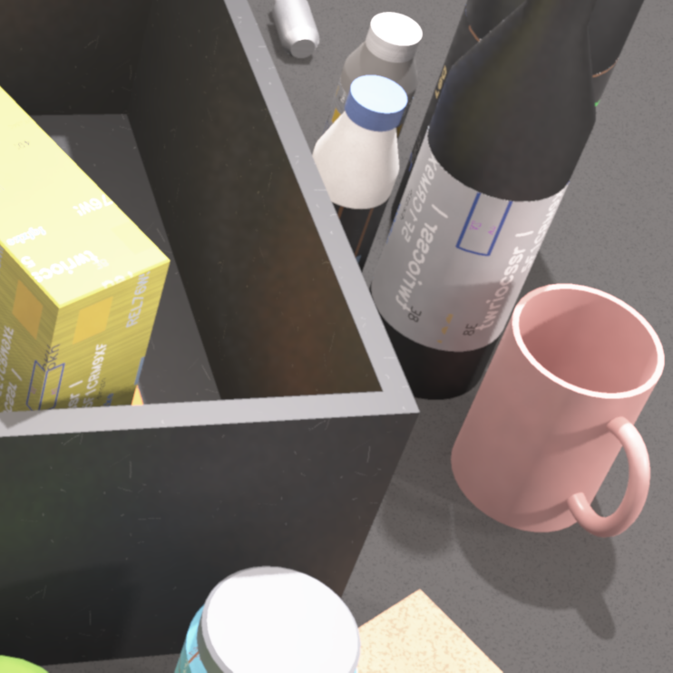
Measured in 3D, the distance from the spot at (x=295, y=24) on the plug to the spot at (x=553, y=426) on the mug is 0.393 m.
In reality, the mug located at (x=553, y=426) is 0.089 m wide.
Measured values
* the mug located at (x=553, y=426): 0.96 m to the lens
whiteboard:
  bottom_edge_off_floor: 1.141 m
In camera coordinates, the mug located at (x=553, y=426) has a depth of 0.96 m.
